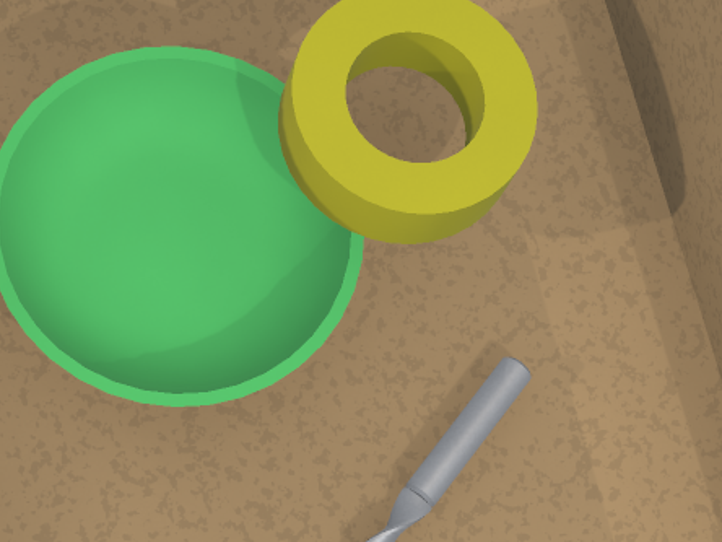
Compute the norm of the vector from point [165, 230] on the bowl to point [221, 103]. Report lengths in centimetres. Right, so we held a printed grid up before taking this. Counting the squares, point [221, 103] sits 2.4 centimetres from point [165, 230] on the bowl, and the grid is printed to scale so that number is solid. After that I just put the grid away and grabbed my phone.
2.4 centimetres
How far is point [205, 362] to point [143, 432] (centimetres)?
roughly 1.6 centimetres
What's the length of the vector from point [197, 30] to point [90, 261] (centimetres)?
roughly 4.8 centimetres
